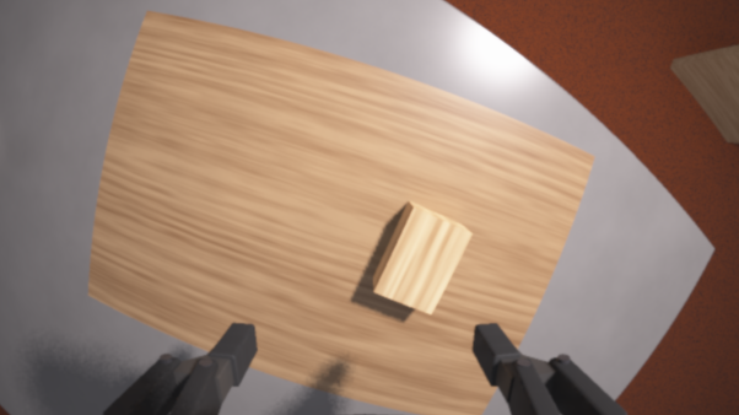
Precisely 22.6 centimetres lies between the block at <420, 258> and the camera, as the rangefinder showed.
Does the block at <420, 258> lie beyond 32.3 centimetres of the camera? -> Nope.
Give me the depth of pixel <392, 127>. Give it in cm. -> 24.1 centimetres.
